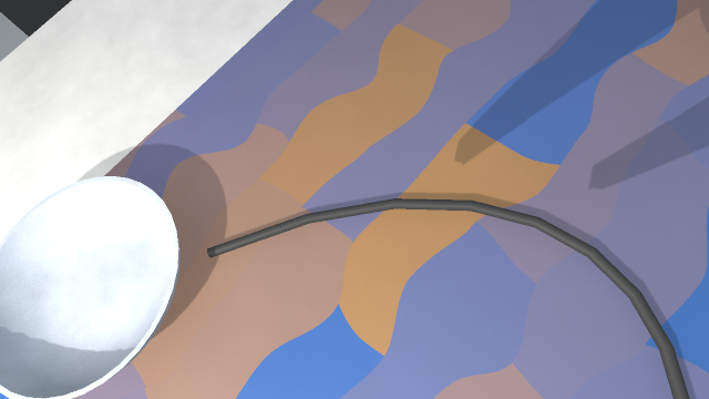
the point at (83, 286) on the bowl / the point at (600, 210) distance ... 31.9 cm
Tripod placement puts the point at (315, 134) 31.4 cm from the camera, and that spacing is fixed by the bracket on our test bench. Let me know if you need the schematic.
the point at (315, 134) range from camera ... 31.4 cm
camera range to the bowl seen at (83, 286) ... 29.8 cm
